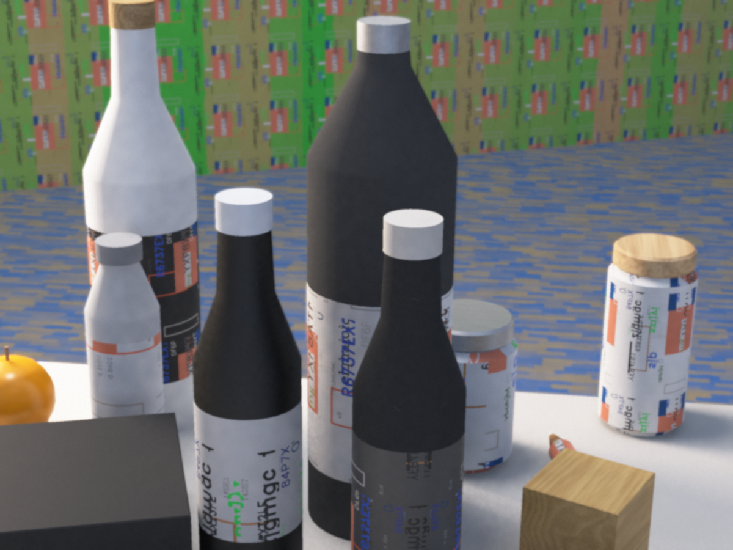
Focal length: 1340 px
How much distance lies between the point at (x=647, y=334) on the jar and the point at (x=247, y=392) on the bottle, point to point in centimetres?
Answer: 33.6 centimetres
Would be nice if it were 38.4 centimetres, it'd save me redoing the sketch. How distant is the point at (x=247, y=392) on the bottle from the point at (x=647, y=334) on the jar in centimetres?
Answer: 33.6 centimetres
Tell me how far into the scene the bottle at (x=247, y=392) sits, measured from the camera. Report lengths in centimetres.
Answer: 71.2 centimetres
